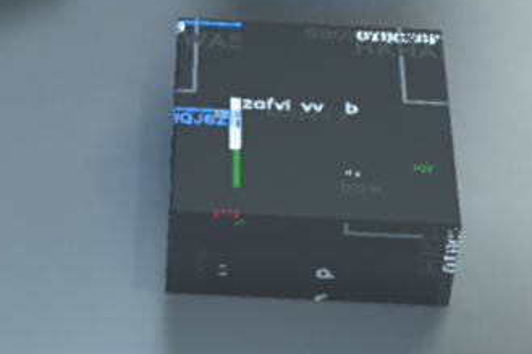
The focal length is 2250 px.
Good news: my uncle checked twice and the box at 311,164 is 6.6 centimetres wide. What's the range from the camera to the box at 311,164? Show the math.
Real size ≈ 6.6 cm (from the question)
Opposite edges: (172, 155), (455, 168)
Size in pixels = √((455 − 172)² + (168 − 155)²) = 283 px
Depth = focal length × real size / size in pixels = 2250 × 6.6 / 283 = 52.5 cm
